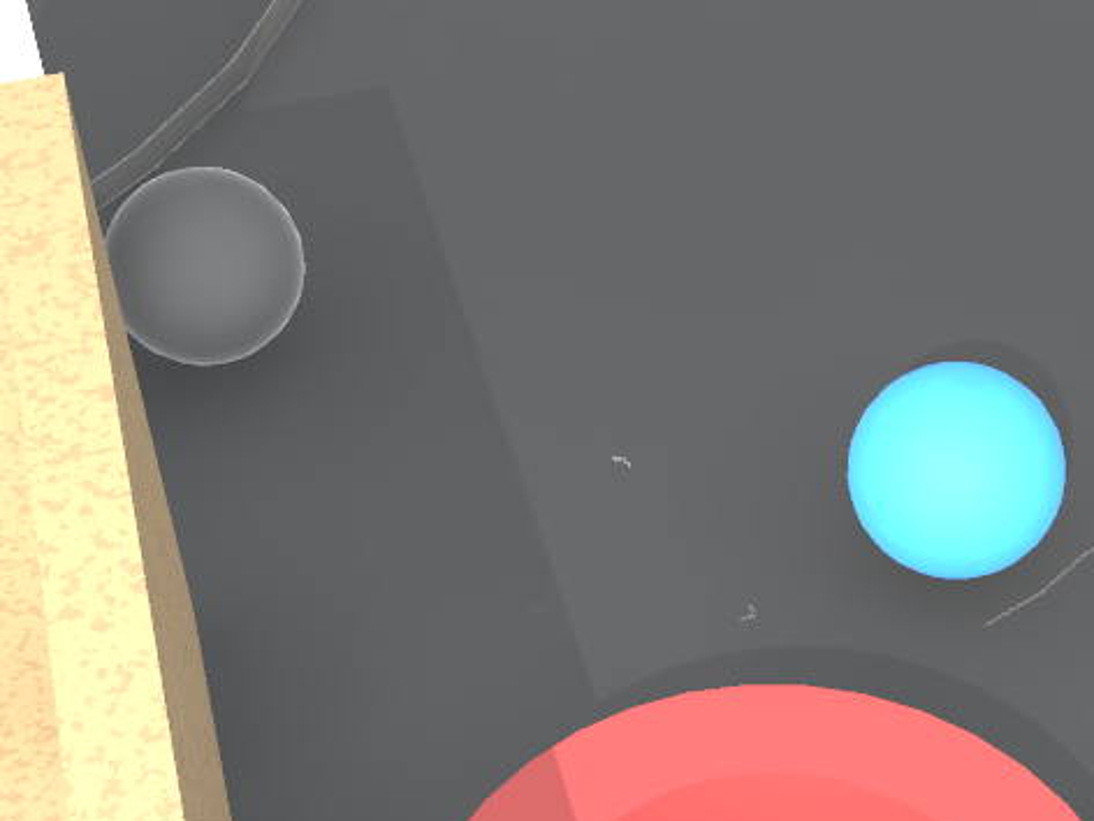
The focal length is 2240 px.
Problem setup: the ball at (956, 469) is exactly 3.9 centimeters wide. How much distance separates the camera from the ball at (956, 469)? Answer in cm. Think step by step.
Real size = 3.9 cm (given)
Opposite edges: (849, 470), (1065, 470)
Apparent size = 1065 − 849 = 216 px
Depth = focal length × real size ÷ apparent size = 2240 × 3.9 ÷ 216 = 40.4 cm
